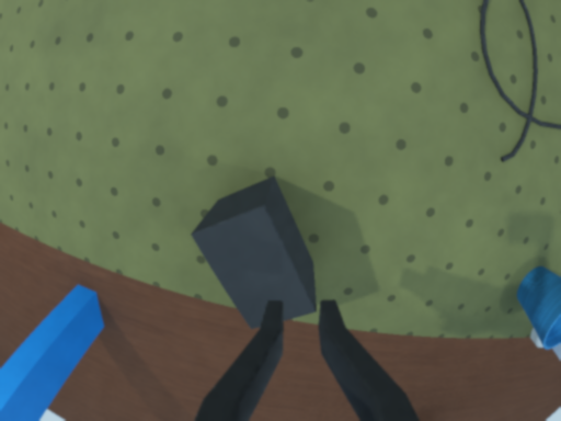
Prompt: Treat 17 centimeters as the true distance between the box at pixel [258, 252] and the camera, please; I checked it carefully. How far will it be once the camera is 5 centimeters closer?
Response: 12 centimeters

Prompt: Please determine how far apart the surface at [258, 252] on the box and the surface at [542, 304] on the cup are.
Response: 31 centimeters

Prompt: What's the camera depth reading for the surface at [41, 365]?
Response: 74.1 centimeters

